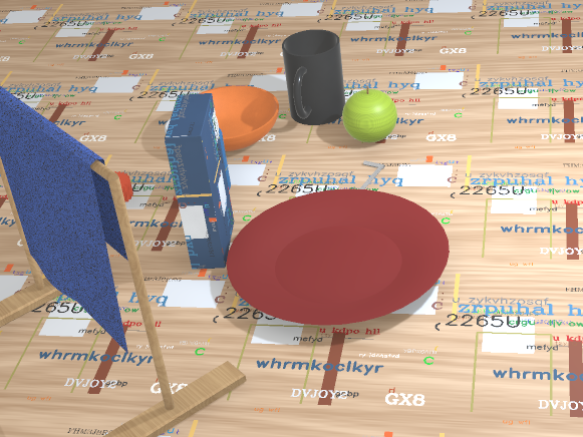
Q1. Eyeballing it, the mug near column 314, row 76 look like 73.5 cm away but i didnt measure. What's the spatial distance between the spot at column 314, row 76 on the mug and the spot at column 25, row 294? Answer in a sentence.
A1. The Euclidean distance from the spot at column 314, row 76 on the mug to the spot at column 25, row 294 measures 47.1 cm.

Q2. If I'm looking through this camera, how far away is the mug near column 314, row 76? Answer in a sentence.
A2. The camera is separated from the mug near column 314, row 76 by 146.3 cm.

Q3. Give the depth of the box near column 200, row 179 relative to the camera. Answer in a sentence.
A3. The camera is separated from the box near column 200, row 179 by 120.3 cm.

